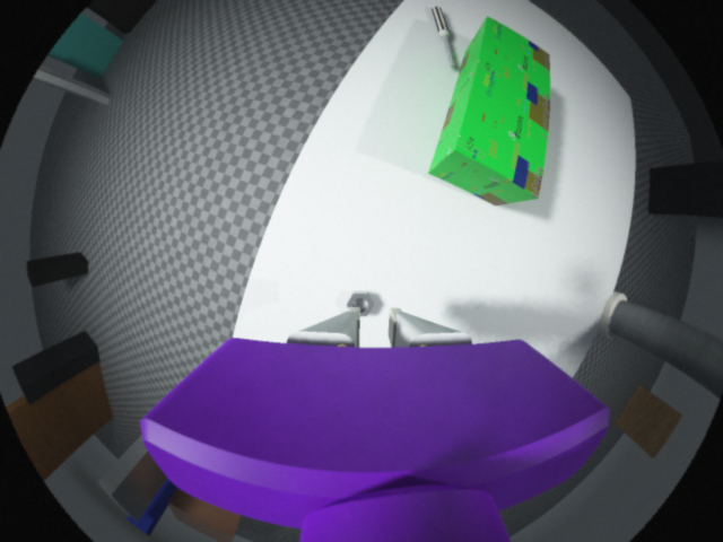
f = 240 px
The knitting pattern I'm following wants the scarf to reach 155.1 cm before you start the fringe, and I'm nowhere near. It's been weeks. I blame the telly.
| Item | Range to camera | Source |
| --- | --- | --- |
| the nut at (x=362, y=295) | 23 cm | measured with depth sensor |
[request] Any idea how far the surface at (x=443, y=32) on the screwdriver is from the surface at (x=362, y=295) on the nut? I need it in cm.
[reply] Straight line: 34.8 cm.
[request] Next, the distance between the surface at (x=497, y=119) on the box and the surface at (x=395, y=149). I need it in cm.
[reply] 10.8 cm
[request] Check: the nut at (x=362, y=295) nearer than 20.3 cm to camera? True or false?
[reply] False.
